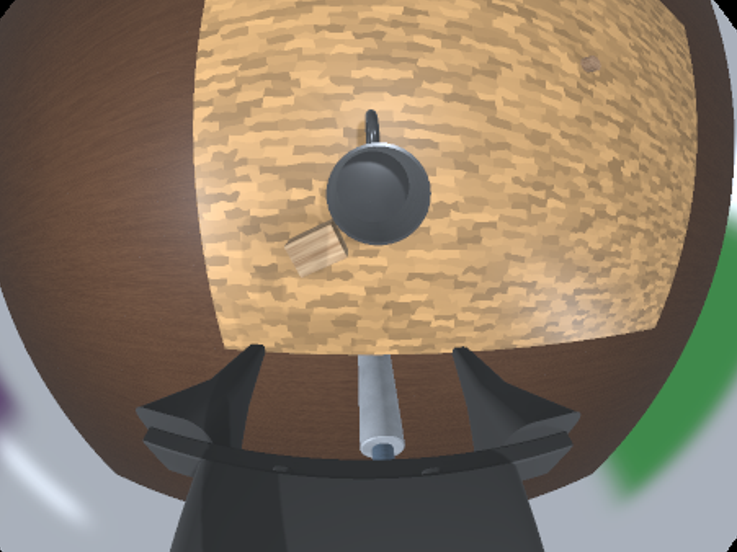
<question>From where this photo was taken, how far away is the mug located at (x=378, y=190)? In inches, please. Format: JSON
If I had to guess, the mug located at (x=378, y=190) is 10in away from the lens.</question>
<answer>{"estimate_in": 12.4}</answer>
